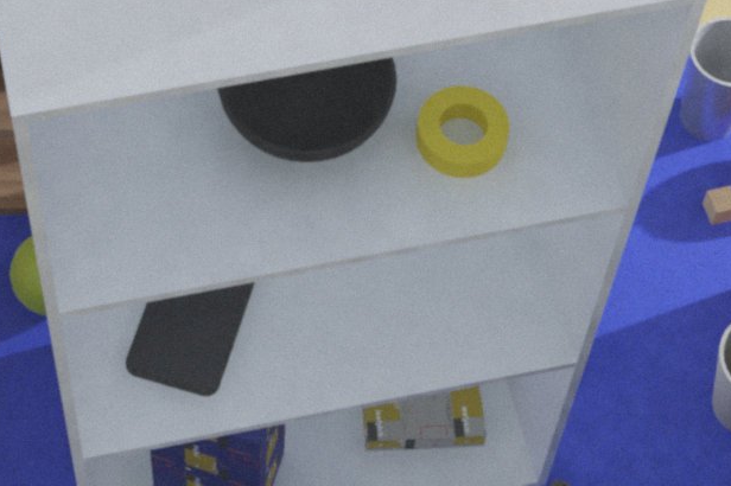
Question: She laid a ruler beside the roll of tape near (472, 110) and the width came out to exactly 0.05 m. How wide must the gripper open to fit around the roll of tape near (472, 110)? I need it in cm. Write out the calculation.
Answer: Physical size ≈ 5.0 cm (as stated)
Answer: 5.0 cm
